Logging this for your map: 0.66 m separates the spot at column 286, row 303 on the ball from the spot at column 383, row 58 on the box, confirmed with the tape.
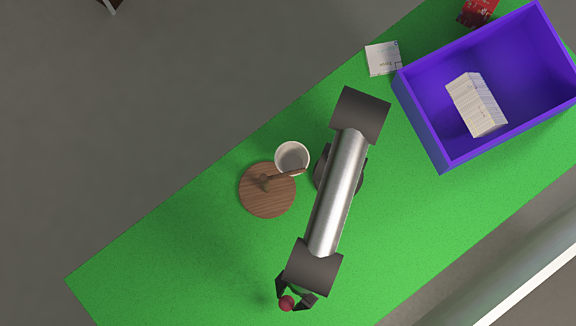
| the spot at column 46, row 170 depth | 3.01 m |
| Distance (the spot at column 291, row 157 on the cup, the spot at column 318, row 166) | 0.12 m |
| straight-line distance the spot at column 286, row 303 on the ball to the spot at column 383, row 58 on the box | 0.66 m |
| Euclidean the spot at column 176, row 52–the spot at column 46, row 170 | 0.56 m |
